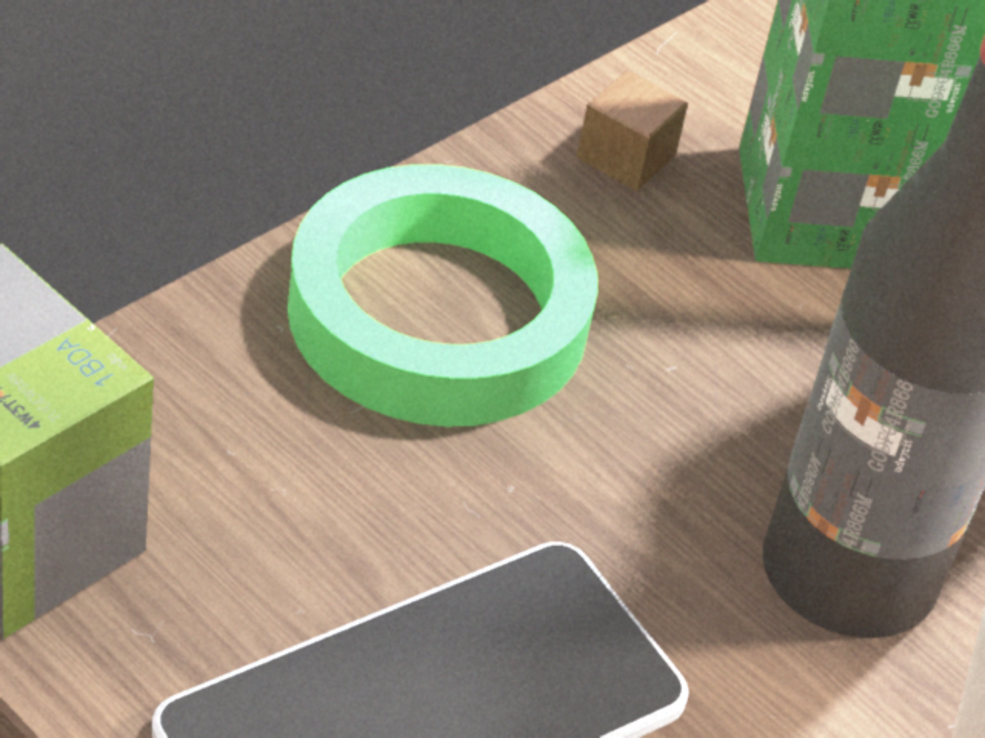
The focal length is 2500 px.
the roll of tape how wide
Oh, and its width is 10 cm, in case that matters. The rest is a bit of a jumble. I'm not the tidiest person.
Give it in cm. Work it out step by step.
True span ≈ 10.0 cm (from the question)
Answer: 10.0 cm
